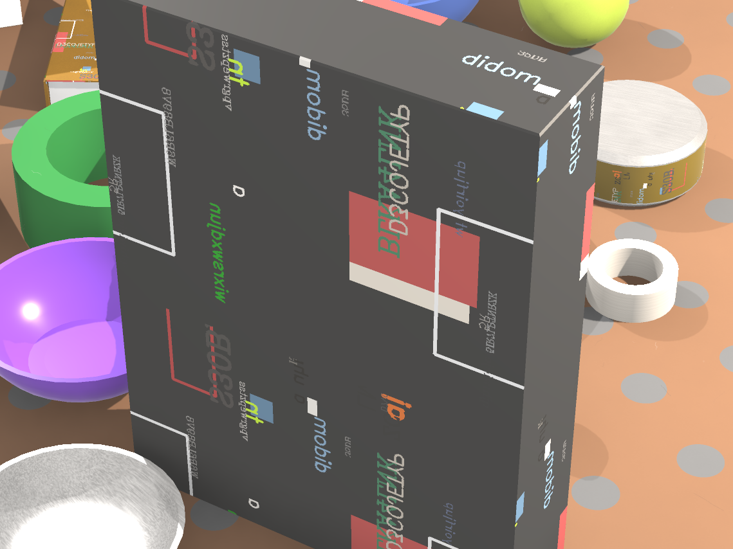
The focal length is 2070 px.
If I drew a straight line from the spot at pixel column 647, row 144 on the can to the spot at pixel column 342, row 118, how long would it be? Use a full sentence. A string stretched from the spot at pixel column 647, row 144 on the can to the spot at pixel column 342, row 118 would measure 0.394 meters.
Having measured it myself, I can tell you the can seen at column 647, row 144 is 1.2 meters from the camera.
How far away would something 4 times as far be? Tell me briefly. That would be 4.8 meters.
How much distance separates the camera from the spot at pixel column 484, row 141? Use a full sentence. Measured from the camera, the spot at pixel column 484, row 141 is 0.796 meters away.
